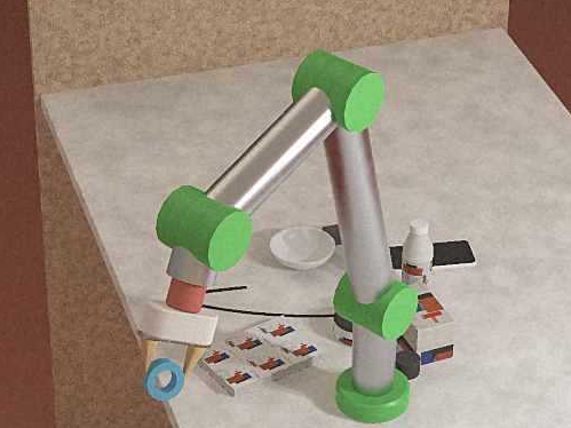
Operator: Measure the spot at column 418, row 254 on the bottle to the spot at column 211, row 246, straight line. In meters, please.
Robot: 0.76
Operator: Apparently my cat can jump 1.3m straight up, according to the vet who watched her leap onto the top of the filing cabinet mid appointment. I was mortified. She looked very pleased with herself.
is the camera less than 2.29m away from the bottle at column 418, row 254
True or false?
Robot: false
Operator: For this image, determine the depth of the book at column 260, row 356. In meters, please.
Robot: 3.48
